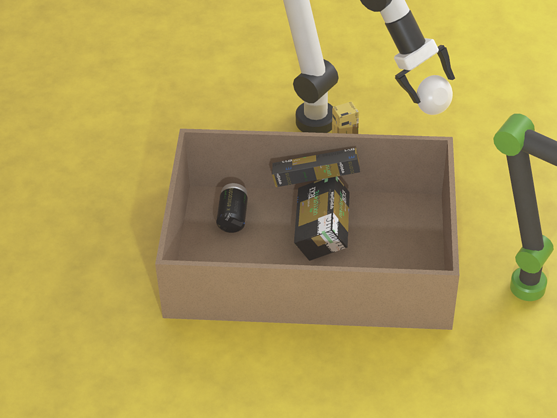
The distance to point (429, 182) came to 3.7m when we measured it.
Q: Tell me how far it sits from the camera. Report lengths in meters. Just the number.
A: 3.7
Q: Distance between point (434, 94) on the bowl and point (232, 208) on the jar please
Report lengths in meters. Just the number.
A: 0.7
